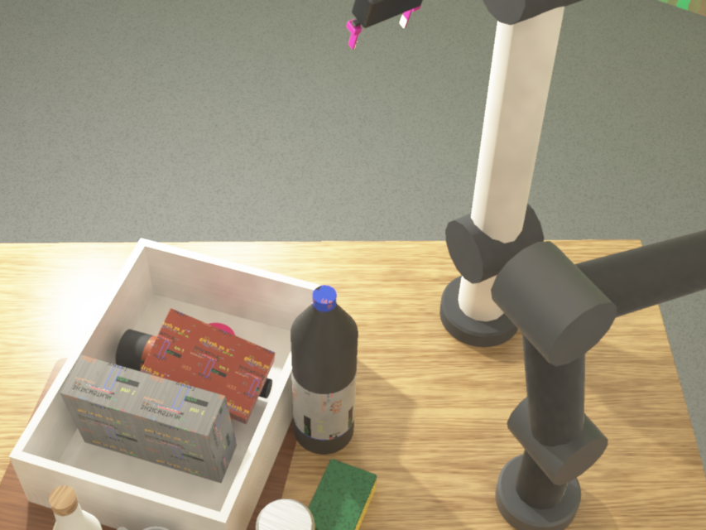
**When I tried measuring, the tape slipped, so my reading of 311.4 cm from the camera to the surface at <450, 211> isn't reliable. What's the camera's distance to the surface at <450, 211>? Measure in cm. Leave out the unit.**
270.1

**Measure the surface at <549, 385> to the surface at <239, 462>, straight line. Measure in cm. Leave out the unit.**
52.9

